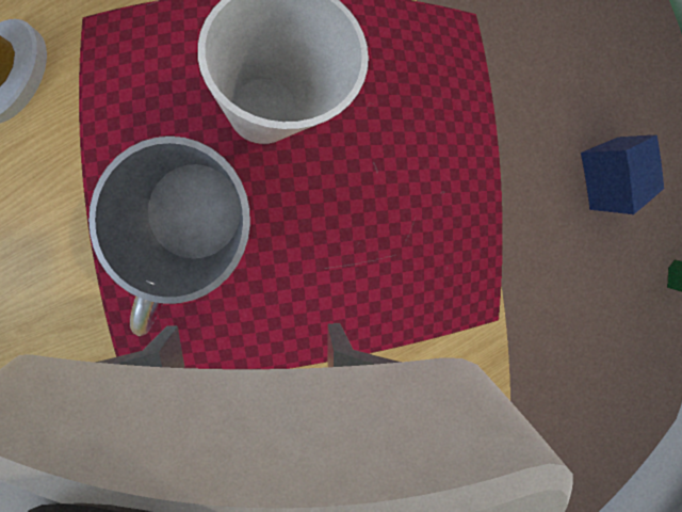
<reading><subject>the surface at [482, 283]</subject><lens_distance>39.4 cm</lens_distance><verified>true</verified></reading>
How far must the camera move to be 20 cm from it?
It works out to 19.4 cm.

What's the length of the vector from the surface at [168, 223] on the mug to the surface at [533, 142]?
Measured point to point, the surface at [168, 223] on the mug and the surface at [533, 142] are 178.2 cm apart.

